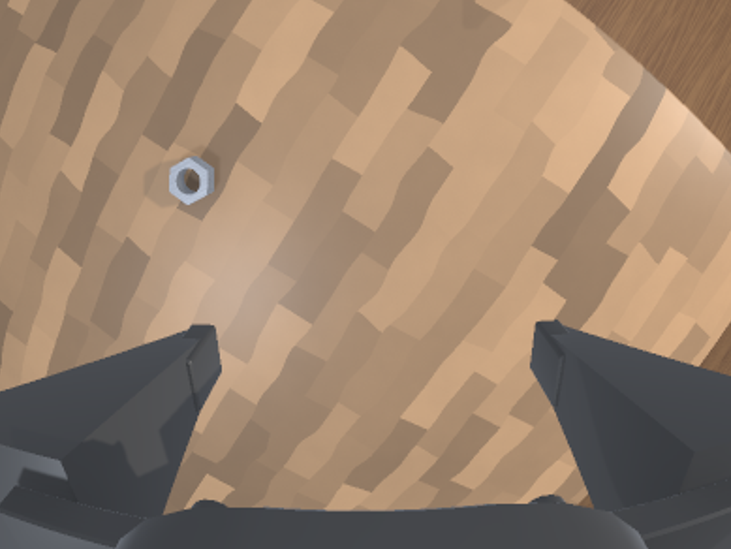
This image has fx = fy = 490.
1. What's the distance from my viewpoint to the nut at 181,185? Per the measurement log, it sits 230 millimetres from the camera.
230 millimetres, as you mentioned.
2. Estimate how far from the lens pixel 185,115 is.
224 millimetres.
